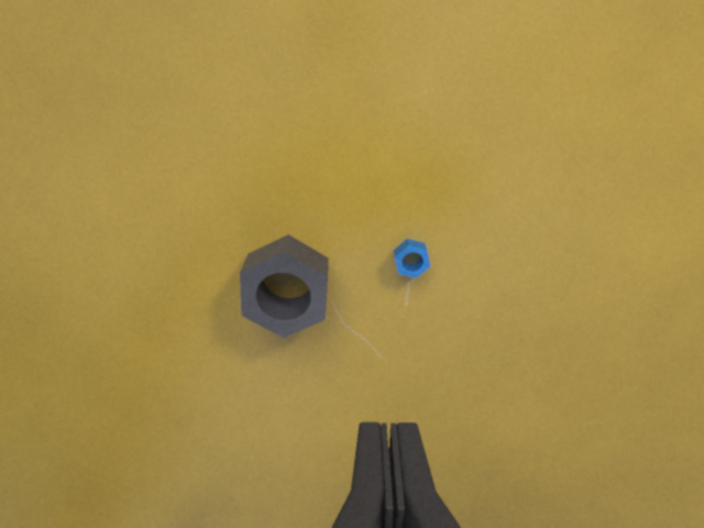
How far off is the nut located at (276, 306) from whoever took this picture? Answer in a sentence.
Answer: The distance from the camera to the nut located at (276, 306) is 19.8 cm.
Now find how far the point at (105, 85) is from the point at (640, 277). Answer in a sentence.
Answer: A string stretched from the point at (640, 277) to the point at (105, 85) would measure 21.6 cm.
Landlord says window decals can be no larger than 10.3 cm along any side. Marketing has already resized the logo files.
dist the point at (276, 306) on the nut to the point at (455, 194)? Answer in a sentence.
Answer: A string stretched from the point at (276, 306) on the nut to the point at (455, 194) would measure 8.2 cm.
